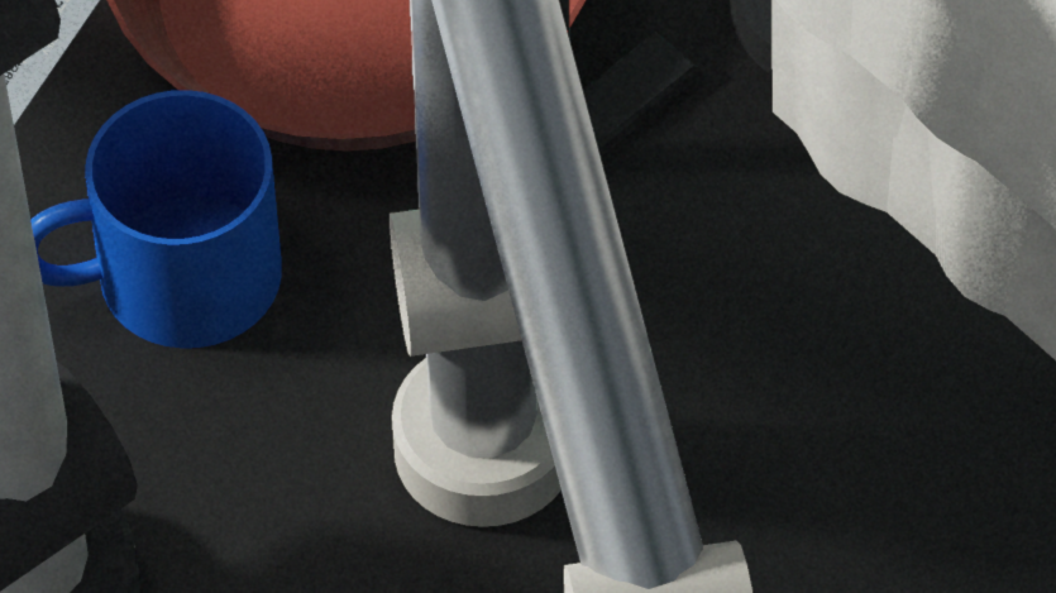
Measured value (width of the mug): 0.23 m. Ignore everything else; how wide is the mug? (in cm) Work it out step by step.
Actual size = 23.0 cm (your figure)
Answer: 23.0 cm
